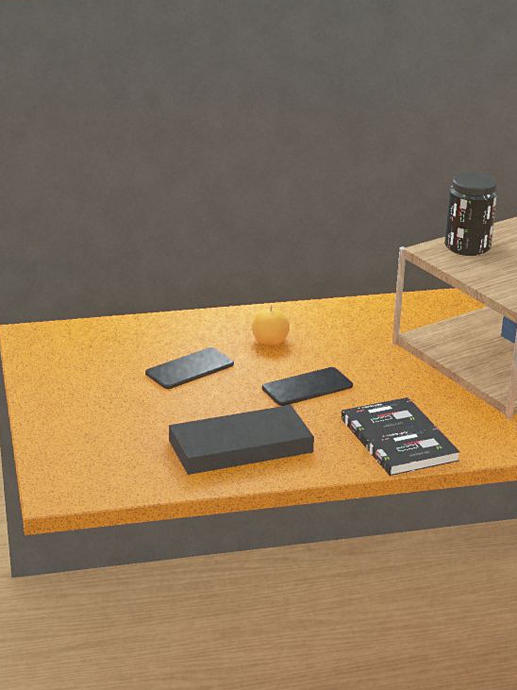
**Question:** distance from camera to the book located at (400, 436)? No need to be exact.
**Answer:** About 7 ft.

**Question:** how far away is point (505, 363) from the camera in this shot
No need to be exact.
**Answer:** About 8 ft.

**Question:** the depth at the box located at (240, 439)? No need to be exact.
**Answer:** About 7 ft.

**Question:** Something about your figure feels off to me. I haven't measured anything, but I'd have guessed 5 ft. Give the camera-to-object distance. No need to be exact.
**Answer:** About 7 ft.

